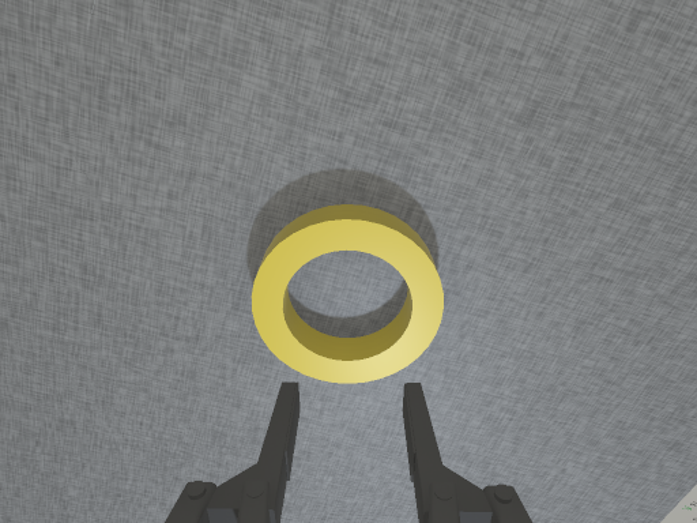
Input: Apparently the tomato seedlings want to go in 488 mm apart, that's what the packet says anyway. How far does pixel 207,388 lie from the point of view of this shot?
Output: Around 329 mm.
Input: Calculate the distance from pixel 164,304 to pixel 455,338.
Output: Around 192 mm.
